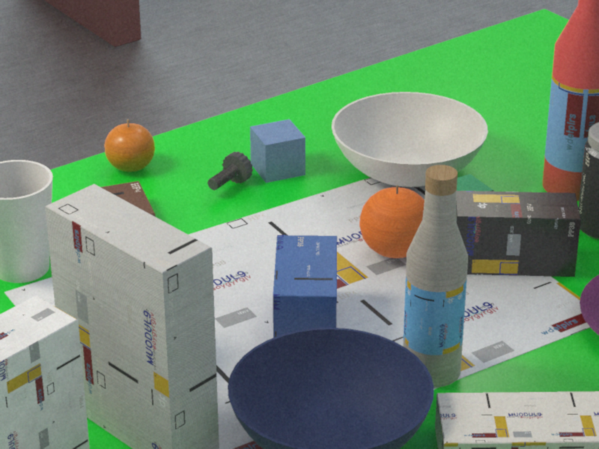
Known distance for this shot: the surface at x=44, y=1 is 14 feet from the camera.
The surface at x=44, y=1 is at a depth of 14 feet.
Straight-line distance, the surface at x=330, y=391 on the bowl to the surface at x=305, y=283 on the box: 0.4 feet.
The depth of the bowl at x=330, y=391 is 5.2 feet.
